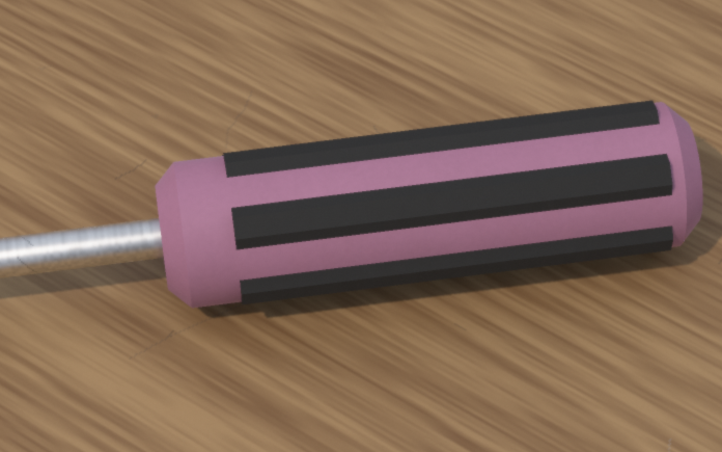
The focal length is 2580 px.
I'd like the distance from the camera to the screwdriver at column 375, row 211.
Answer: Somewhere near 354 mm.
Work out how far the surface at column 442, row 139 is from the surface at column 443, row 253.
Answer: ~16 mm
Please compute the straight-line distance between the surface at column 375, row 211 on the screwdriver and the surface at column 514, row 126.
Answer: roughly 24 mm
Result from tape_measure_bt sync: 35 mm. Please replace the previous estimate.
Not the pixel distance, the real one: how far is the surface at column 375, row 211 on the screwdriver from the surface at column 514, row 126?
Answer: It comes to 35 mm.
